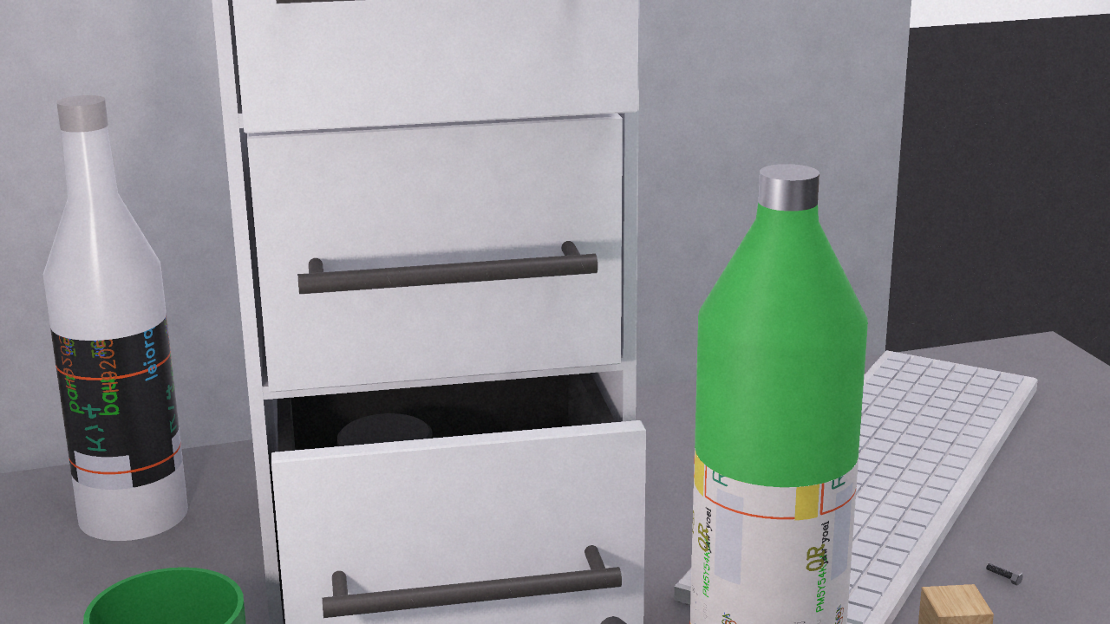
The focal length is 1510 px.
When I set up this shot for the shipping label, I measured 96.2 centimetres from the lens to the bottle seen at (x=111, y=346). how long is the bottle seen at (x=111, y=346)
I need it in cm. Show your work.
Distance = 96.2 cm (given)
Endpoints: (80, 95), (135, 539)
Apparent size = sqrt((135 - 80)^2 + (539 - 95)^2) = 447 px
Physical size = distance * apparent size / focal length = 96.2 * 447 / 1510 = 28.5 cm
